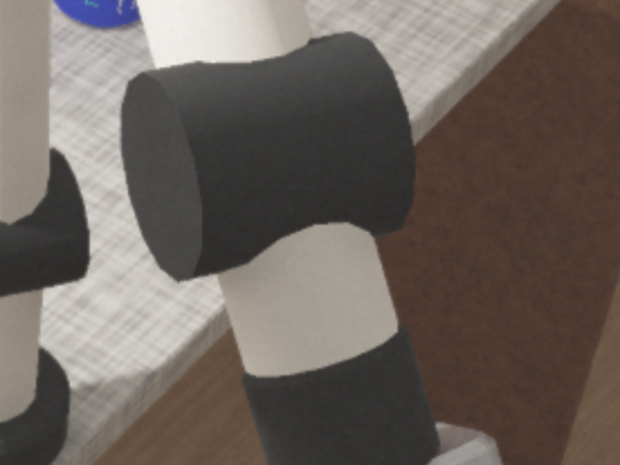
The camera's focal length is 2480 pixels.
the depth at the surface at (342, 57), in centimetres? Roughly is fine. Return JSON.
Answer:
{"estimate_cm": 83}
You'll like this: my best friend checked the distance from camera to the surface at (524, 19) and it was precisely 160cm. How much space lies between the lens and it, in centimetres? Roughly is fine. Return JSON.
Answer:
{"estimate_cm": 160}
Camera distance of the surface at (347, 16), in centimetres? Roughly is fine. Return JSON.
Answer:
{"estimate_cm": 157}
